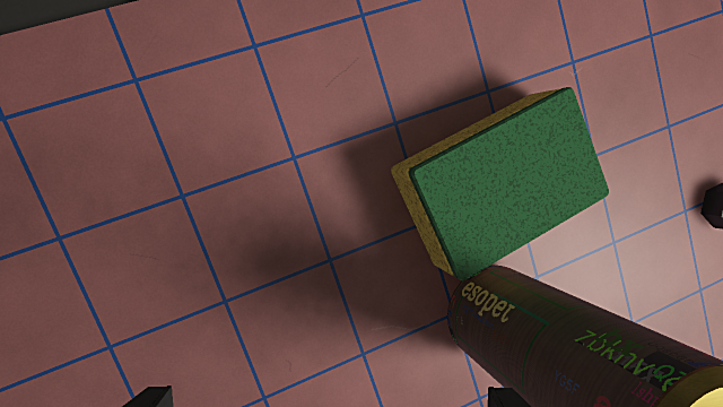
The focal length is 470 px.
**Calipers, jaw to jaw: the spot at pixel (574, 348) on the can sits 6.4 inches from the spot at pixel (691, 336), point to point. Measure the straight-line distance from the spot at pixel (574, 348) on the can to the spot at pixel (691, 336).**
6.4 inches

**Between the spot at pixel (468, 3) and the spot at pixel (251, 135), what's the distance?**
4.2 inches

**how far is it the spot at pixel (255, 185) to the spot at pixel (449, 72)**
3.7 inches

